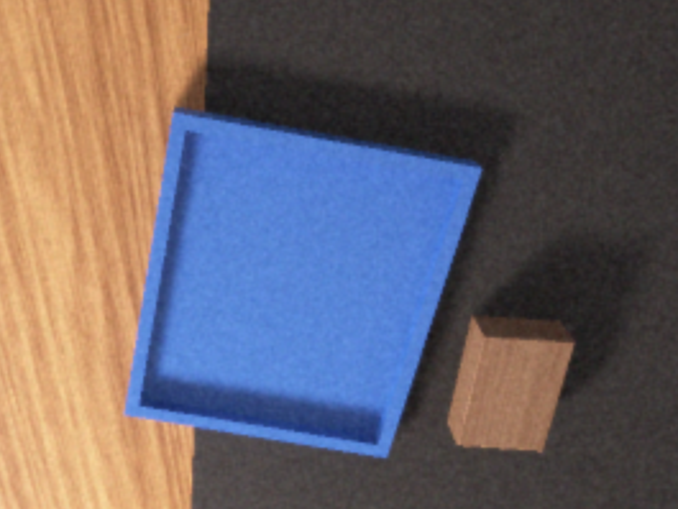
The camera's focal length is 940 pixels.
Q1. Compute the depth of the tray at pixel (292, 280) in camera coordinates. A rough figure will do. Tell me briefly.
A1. Somewhere near 40cm.

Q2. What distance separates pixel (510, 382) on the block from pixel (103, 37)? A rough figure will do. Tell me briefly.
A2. I get 22cm.

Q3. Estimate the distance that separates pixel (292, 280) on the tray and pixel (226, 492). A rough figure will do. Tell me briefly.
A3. It's about 12cm.

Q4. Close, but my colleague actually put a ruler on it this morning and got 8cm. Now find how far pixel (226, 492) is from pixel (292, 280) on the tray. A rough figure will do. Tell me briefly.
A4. Straight line: 8cm.

